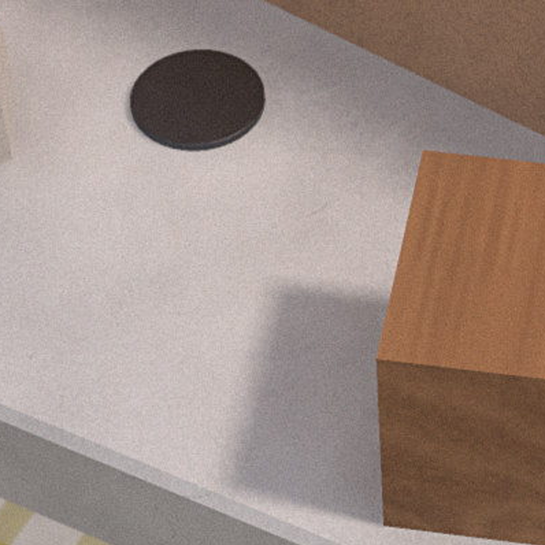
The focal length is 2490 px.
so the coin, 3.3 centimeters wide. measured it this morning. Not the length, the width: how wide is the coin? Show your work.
Real size ≈ 3.3 cm, as given
So the width is 3.3 cm.
